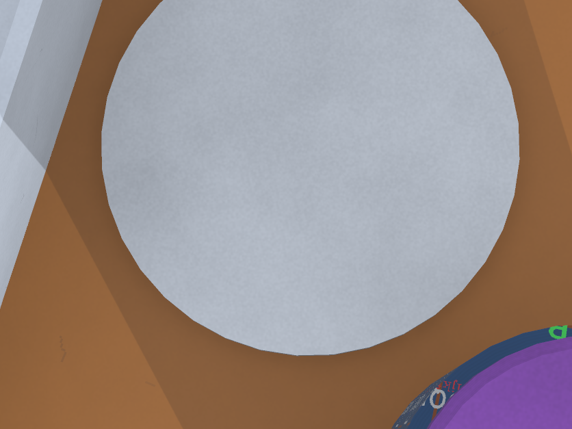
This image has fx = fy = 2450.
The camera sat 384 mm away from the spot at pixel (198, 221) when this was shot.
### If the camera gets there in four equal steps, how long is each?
96 mm.

